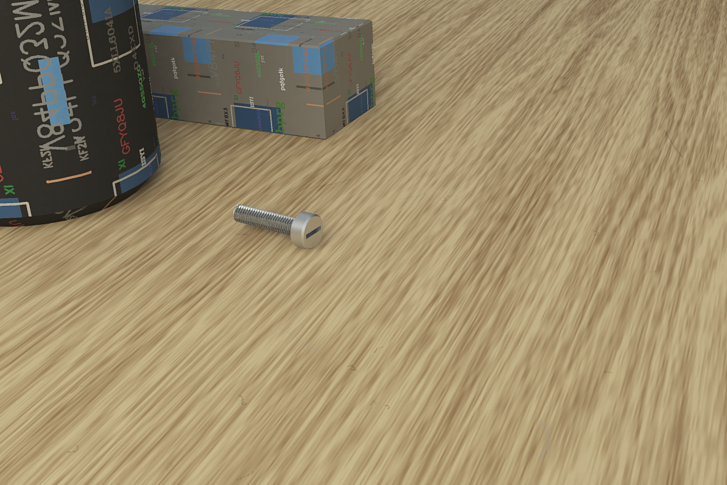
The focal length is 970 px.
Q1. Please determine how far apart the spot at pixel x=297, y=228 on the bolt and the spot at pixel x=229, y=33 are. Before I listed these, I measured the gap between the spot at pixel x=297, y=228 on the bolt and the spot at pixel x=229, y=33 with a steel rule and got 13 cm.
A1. 13 cm

